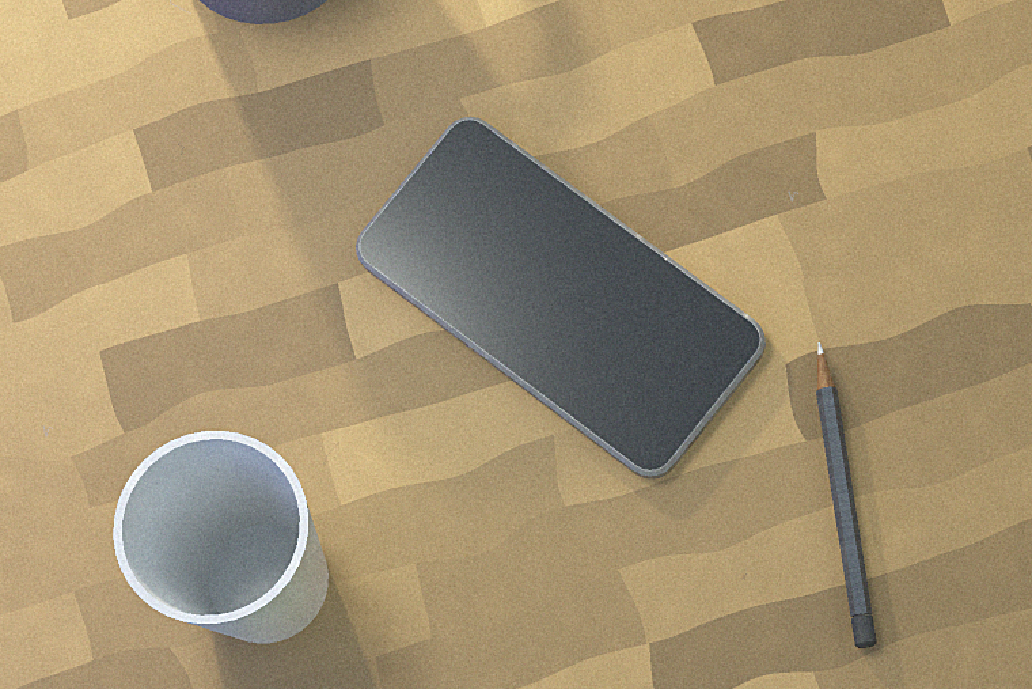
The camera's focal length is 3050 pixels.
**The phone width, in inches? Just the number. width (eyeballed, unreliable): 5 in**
3

